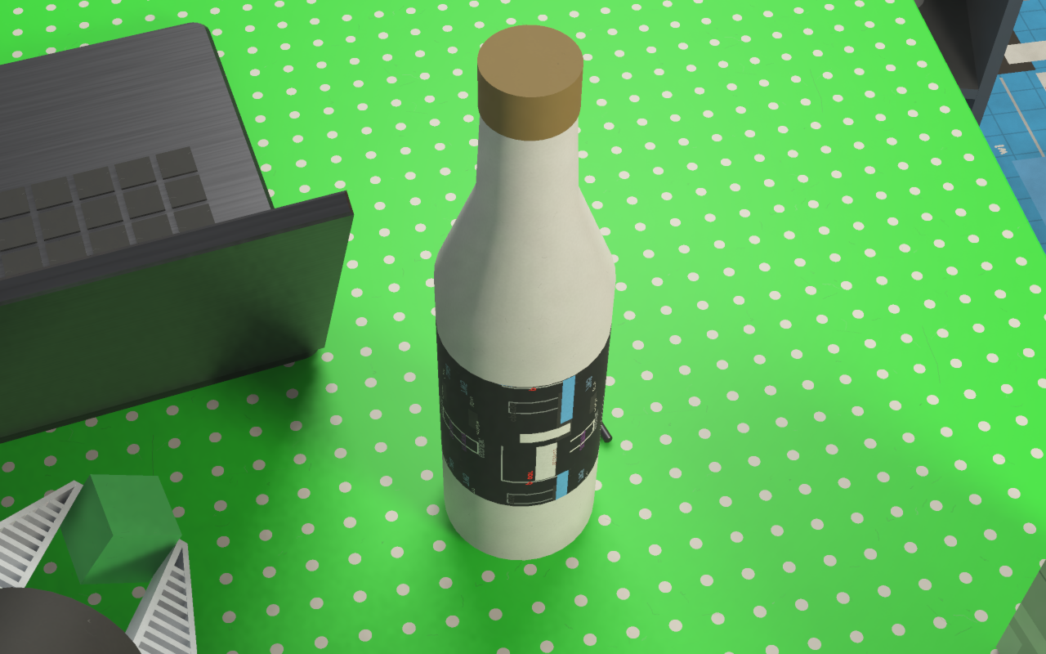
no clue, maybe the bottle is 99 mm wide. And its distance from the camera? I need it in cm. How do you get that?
Real size: about 5.8 cm
Endpoints: (435, 292), (614, 292)
Size in the image = 614 - 435 = 179 px
Focal length: about 1540 px
Depth = focal length * real size / size in the image = 1540 * 5.8 / 179 = 49.9 cm
